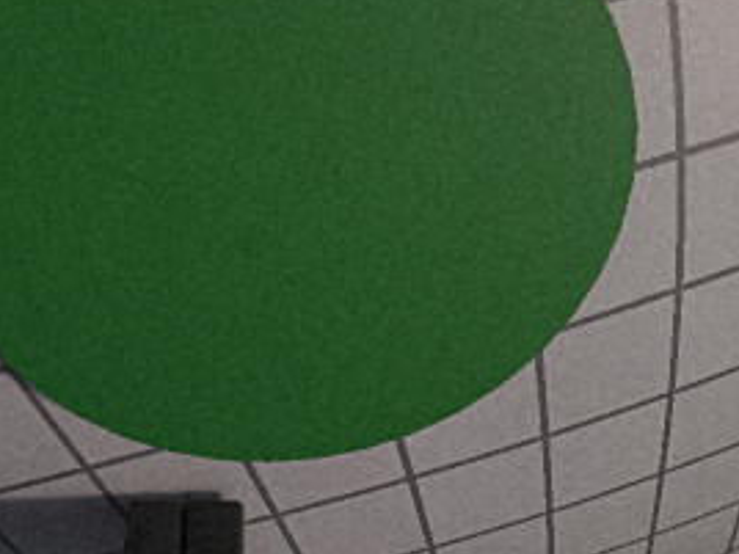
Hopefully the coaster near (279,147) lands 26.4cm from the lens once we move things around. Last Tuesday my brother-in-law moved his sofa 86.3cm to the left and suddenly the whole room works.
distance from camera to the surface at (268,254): 9.3cm
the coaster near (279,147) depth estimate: 8.5cm
